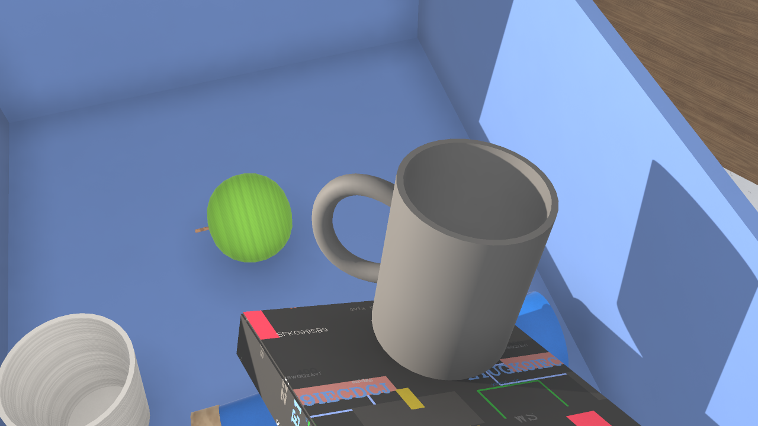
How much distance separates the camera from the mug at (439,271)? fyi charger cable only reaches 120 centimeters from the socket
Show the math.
Real size: about 10.3 cm
Endpoints: (314, 204), (529, 286)
Size in the image = sqrt((529 - 314)^2 + (286 - 204)^2) = 230 px
Focal length: about 720 px
Depth = focal length * real size / size in the image = 720 * 10.3 / 230 = 32.2 cm
